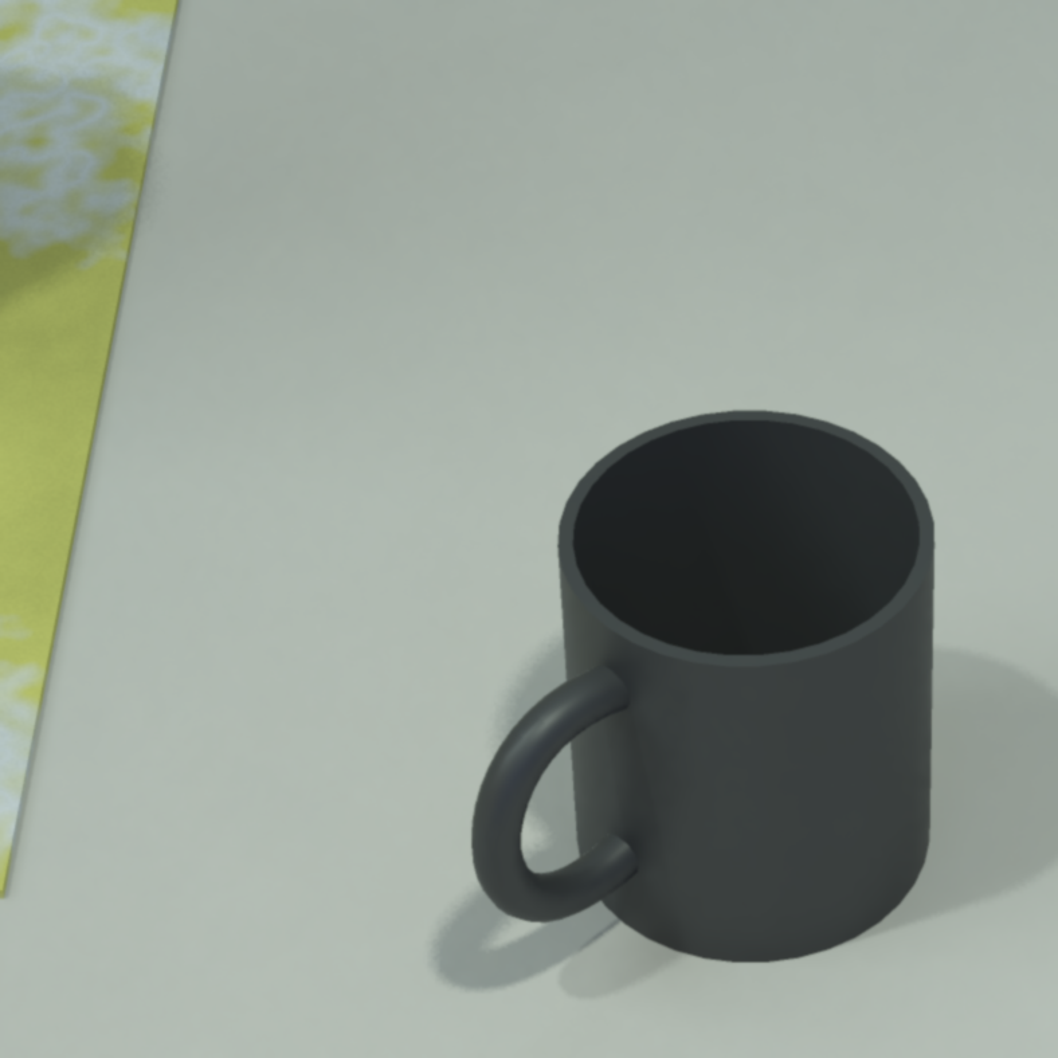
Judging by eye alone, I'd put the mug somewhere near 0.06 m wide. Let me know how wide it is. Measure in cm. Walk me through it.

Distance from the camera ≈ 84.3 cm
Edge pixels: (564, 647), (930, 724)
Size in pixels = √((930 - 564)² + (724 - 647)²) = 374 px
Focal length ≈ 4210 px
True size = distance from the camera × size in pixels / focal length = 84.3 × 374 / 4210 = 7.5 cm
